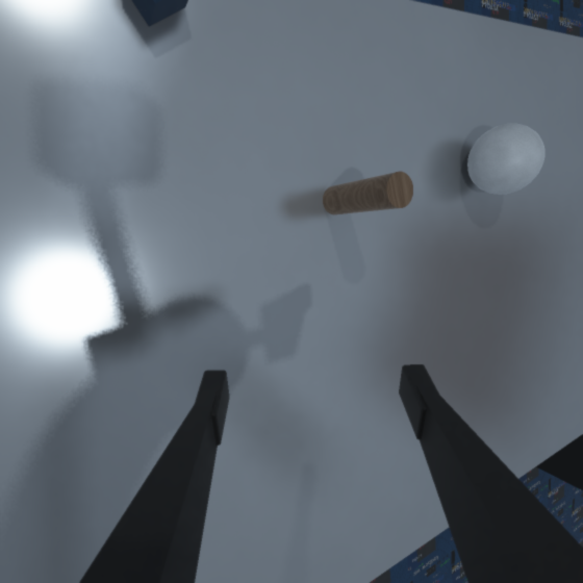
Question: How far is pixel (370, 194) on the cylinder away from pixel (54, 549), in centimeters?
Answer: 32.3

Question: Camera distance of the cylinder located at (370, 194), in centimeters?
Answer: 26.4

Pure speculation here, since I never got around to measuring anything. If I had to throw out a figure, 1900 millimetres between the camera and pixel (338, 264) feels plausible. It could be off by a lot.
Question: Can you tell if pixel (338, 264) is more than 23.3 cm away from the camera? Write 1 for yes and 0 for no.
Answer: 1

